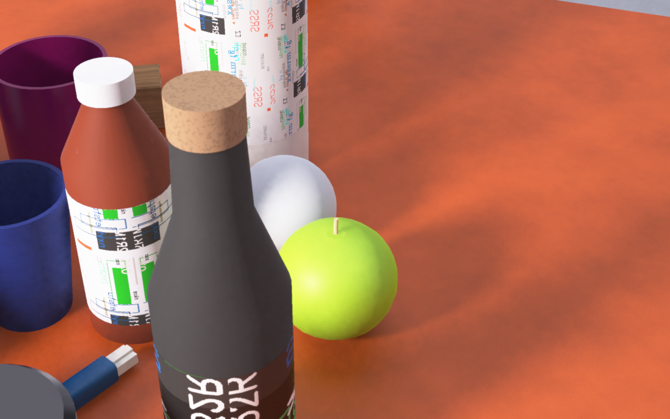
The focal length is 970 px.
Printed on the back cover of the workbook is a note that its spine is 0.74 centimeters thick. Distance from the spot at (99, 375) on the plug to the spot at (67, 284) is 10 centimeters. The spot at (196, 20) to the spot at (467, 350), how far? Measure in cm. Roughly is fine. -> I get 37 centimeters.
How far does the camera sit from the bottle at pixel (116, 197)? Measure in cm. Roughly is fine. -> The depth is 69 centimeters.
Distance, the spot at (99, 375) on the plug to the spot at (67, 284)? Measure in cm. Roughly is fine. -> Straight line: 10 centimeters.
